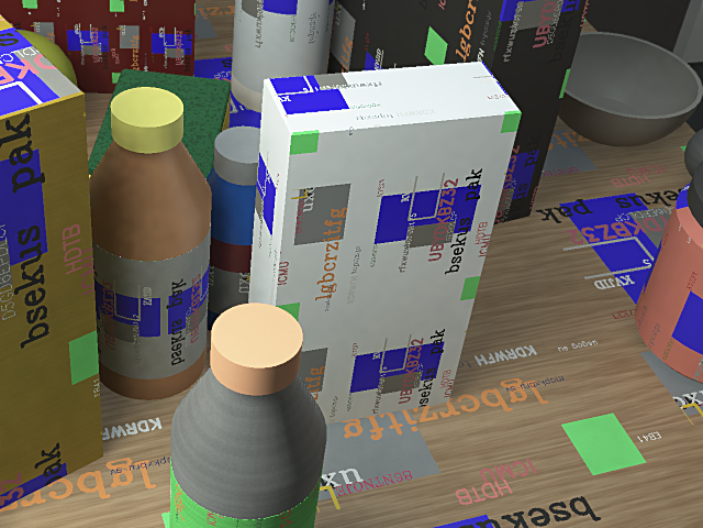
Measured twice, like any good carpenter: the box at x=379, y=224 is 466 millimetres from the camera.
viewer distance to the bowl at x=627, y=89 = 794 millimetres
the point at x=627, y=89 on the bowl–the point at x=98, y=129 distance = 369 millimetres
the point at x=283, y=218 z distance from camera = 446 millimetres
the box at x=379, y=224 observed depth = 466 millimetres
